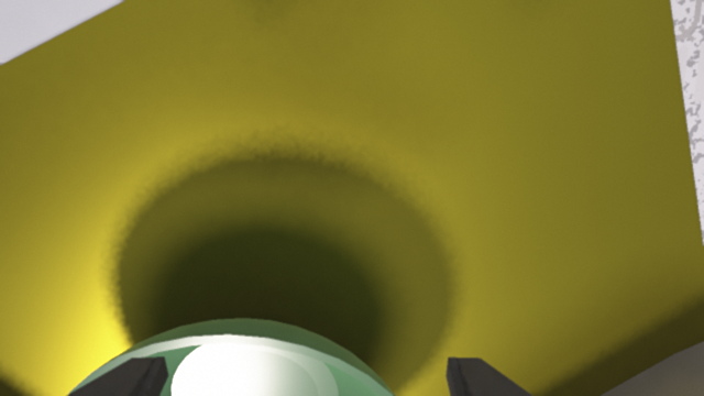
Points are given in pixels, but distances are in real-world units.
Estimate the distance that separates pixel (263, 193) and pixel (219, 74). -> 39 millimetres
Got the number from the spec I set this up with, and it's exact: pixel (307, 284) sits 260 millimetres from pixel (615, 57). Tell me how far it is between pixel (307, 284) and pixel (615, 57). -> 260 millimetres
